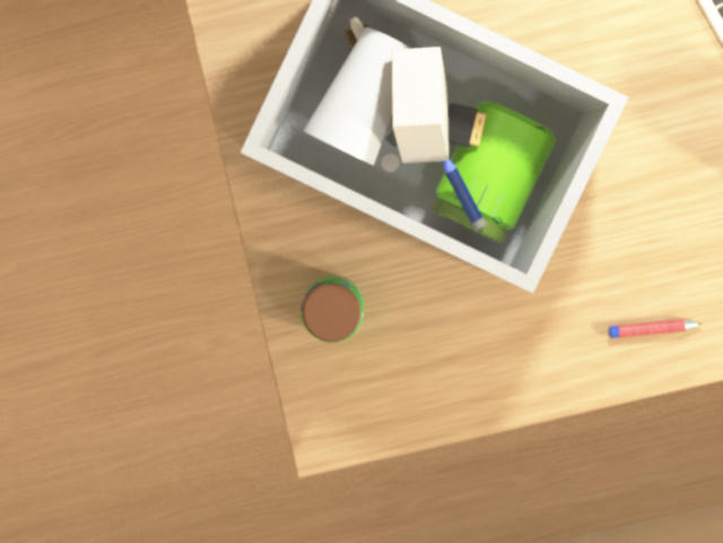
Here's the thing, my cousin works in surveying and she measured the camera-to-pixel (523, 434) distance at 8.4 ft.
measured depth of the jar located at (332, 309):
4.9 ft
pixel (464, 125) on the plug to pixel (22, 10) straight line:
4 ft
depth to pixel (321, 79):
5.3 ft
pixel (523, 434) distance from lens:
8.4 ft
